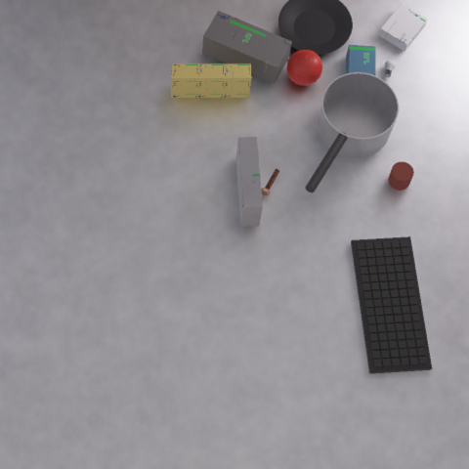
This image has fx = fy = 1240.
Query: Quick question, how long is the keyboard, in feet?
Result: 1
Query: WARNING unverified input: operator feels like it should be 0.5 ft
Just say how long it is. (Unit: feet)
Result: 1
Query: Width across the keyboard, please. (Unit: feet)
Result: 0.4
